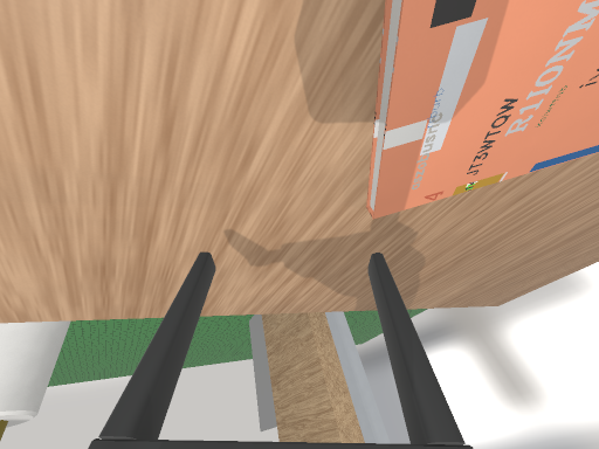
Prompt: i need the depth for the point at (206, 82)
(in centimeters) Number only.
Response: 8.4

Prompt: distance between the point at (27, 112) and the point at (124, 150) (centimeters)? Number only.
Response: 2.7

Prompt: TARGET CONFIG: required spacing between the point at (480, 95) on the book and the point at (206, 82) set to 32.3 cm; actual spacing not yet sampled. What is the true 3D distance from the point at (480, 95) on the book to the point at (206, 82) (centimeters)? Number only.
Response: 11.1

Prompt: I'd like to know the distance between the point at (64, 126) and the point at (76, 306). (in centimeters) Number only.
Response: 14.6

